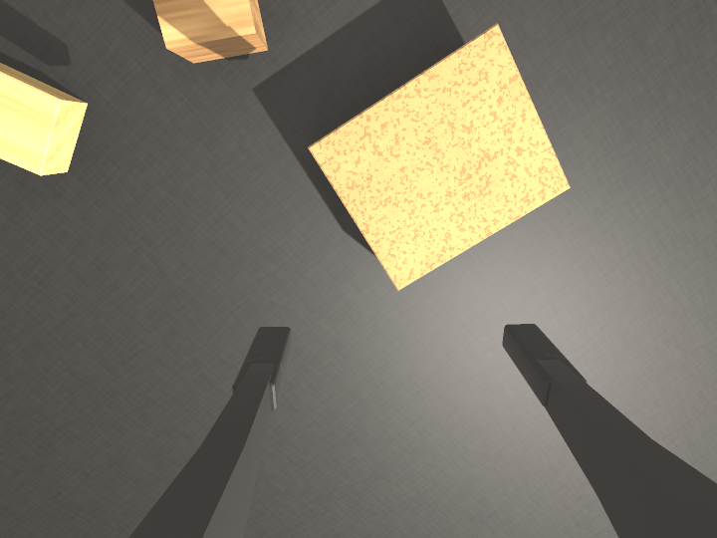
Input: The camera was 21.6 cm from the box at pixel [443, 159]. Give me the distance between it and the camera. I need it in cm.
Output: 21.6
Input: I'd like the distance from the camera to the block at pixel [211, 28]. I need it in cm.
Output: 19.8
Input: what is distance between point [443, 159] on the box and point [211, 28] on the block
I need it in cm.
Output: 12.7
